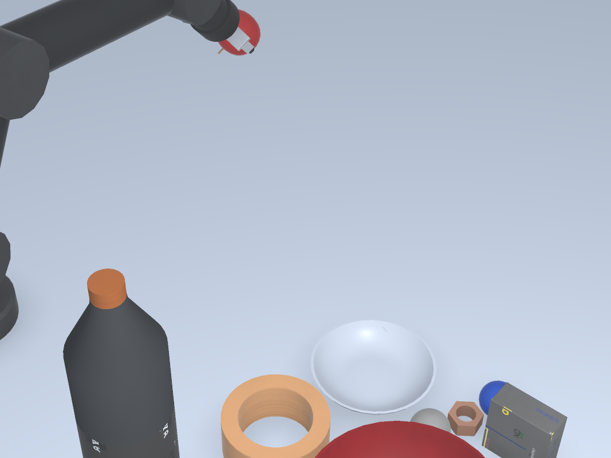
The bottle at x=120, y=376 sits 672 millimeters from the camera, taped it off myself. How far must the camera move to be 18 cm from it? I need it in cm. 49.2 cm
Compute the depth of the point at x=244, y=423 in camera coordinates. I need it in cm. Approx. 86 cm
